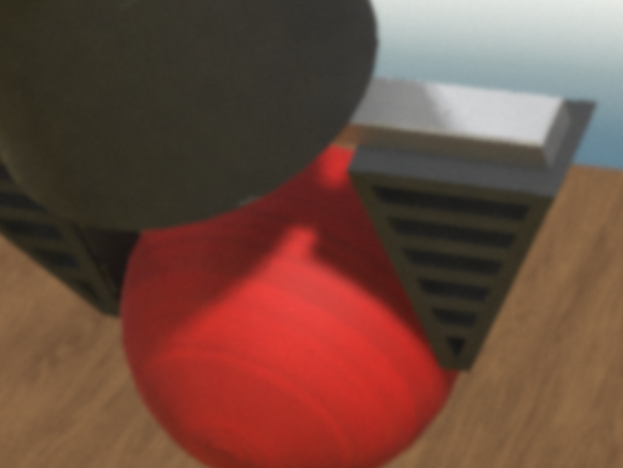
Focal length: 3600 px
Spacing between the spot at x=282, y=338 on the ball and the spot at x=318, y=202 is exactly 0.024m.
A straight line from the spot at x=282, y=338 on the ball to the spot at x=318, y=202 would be 0.024m long.
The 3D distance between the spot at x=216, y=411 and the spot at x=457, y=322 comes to 0.043m.
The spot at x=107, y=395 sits 3.868m from the camera.
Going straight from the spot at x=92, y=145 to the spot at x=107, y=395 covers 3.338m.
